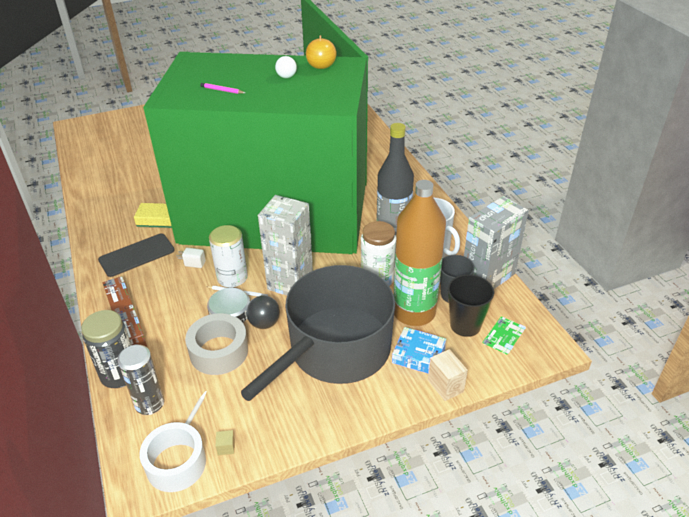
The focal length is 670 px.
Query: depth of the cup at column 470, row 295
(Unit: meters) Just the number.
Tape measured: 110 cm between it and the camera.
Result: 1.1
